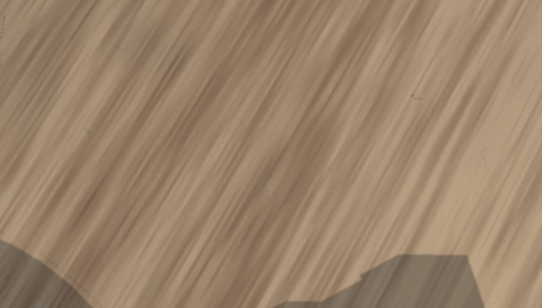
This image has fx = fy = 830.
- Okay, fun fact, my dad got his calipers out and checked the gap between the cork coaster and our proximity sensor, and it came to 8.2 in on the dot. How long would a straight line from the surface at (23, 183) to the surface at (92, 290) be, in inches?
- 1.4 in.
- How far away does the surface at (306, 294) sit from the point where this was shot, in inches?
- 8.3 in.
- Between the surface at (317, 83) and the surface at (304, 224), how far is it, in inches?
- 1.5 in.
